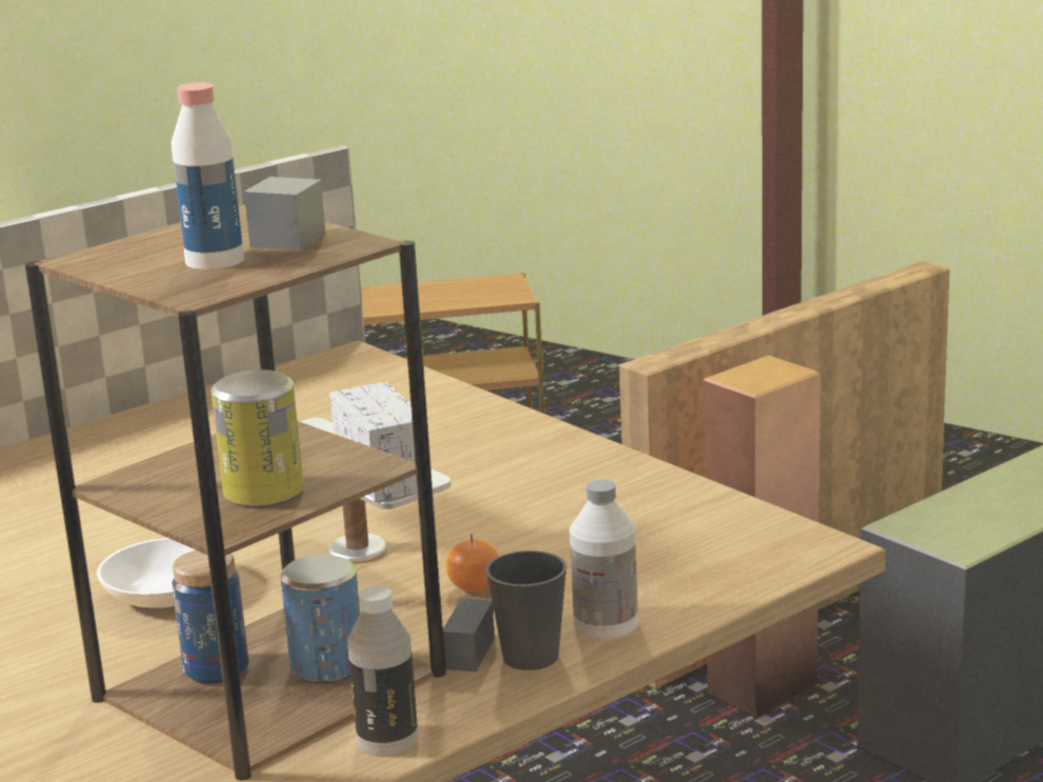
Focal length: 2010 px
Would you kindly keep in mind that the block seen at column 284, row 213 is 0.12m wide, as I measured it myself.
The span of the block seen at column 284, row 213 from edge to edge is 0.12m.
